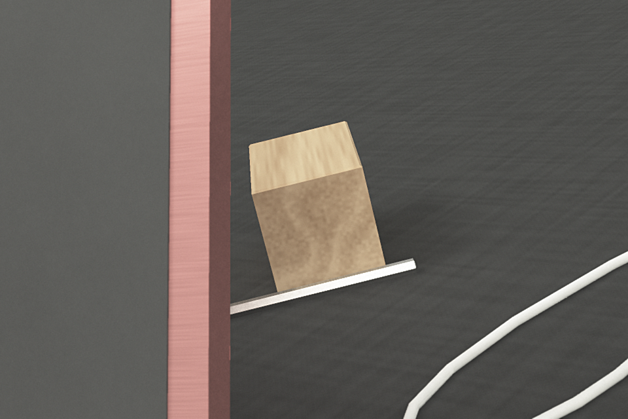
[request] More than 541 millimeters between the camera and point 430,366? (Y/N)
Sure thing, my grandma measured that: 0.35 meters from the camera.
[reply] N
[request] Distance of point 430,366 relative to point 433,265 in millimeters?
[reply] 69
